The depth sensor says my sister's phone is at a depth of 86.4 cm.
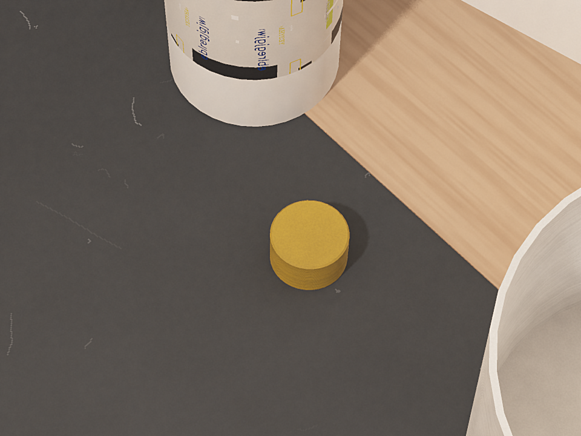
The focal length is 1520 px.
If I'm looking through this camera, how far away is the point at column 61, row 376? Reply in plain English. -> Roughly 69.5 cm.
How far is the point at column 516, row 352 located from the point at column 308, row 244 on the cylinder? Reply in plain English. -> Approximately 10.8 cm.
